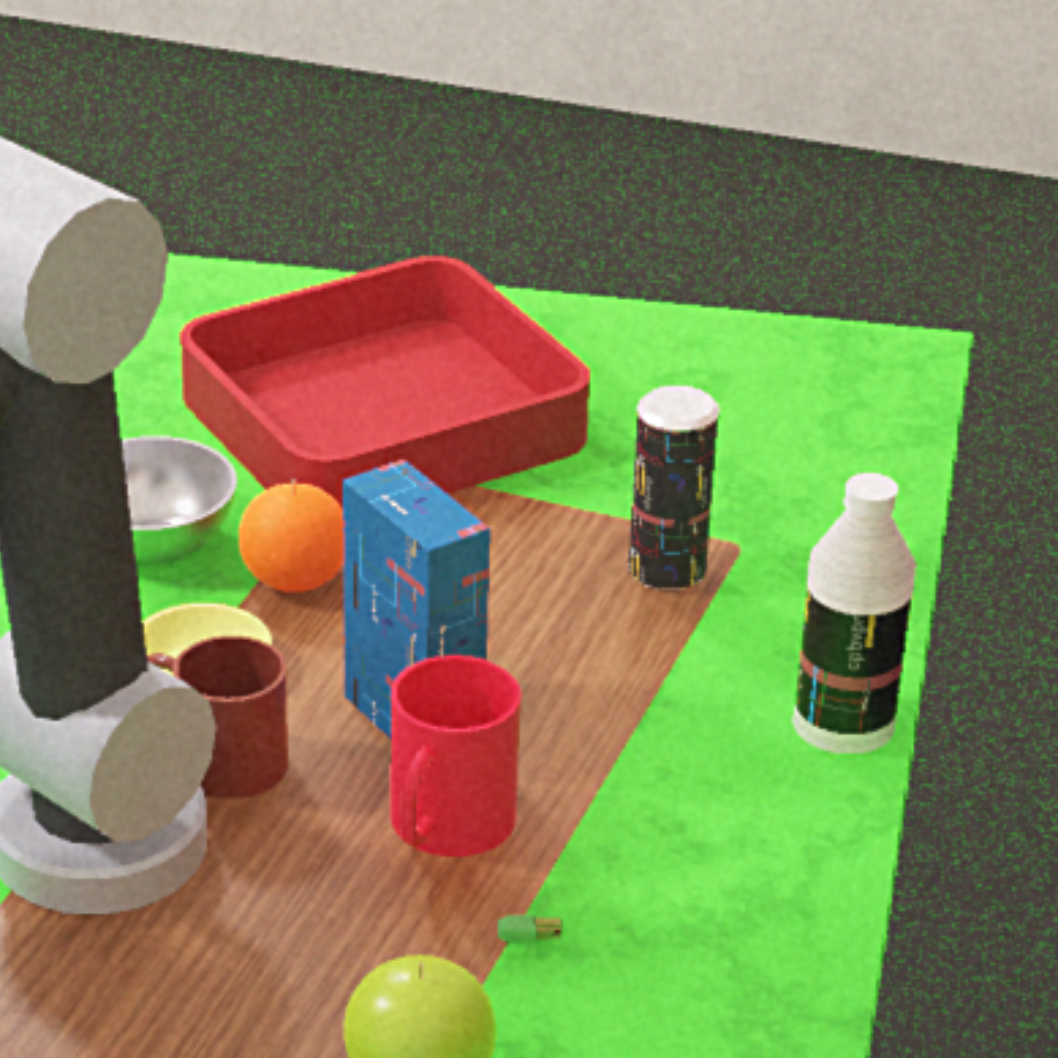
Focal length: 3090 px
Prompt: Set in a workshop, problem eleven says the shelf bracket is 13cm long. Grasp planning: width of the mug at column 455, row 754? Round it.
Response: Something like 7cm.

